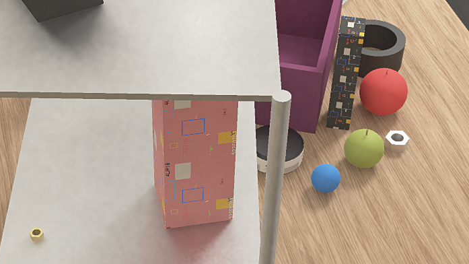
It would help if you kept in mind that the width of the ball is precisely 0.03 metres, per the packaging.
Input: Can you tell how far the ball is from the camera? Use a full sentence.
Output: In camera coordinates, the ball has a depth of 0.99 metres.
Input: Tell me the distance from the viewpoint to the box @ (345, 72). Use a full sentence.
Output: The distance between the lens and the box @ (345, 72) is 1.03 metres.
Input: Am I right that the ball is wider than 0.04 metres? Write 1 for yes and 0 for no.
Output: 0
